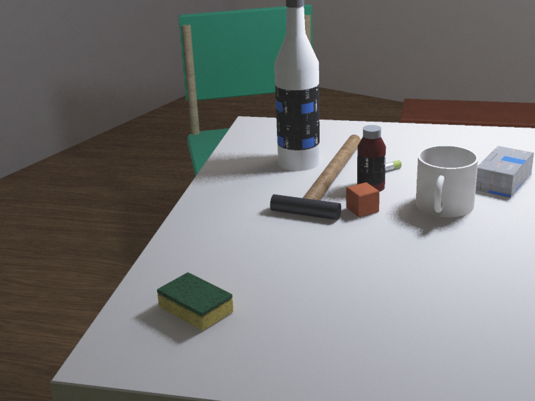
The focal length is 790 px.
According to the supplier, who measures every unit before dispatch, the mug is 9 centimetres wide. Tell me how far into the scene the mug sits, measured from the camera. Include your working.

Actual size = 9.0 cm (given)
Edges: (416, 179), (475, 182)
Apparent size = sqrt((475 - 416)**2 + (182 - 179)**2) = 59 px
Distance from the camera = focal length * actual size / apparent size = 790 * 9.0 / 59 = 120.5 cm
